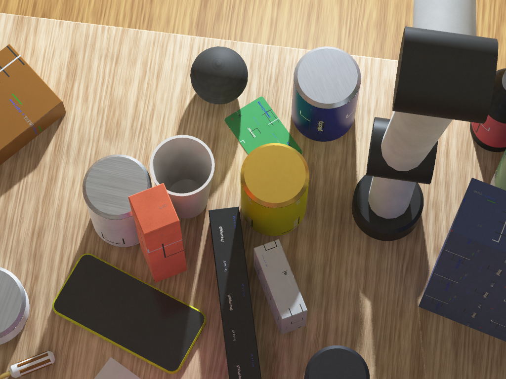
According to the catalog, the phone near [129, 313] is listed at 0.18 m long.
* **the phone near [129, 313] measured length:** 0.18 m
